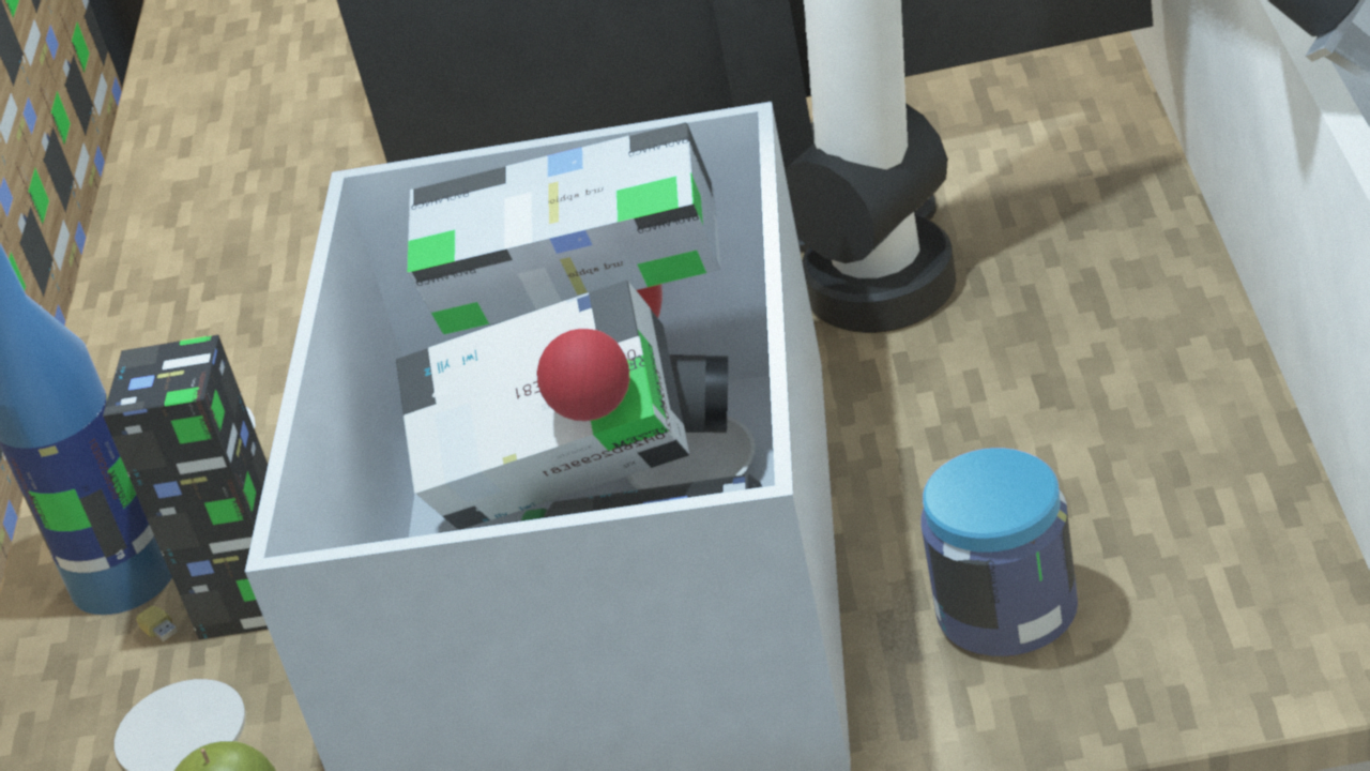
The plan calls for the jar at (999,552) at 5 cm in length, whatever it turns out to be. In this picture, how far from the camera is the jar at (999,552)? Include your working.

Real size ≈ 12.4 cm
Edges: (986, 448), (1010, 655)
Size in the image = √((1010 - 986)² + (655 - 448)²) = 208 px
Focal length ≈ 2390 px
Distance from the camera = focal length · real size / size in the image = 2390 · 12.4 / 208 = 142.5 cm
